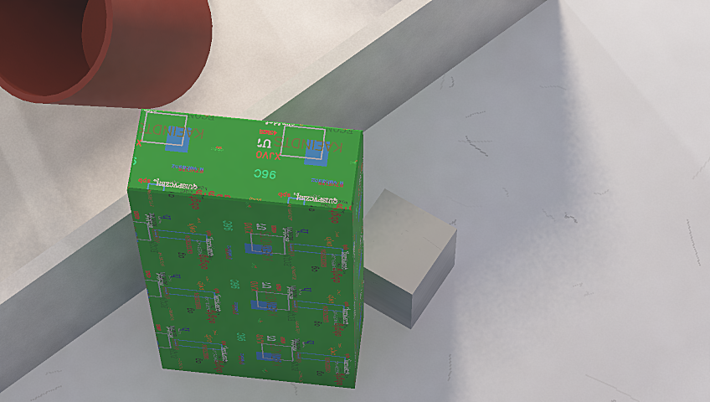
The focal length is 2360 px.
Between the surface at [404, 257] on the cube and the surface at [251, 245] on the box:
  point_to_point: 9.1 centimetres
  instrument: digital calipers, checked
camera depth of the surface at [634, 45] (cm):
82.4
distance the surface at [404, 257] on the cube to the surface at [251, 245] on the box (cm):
9.1
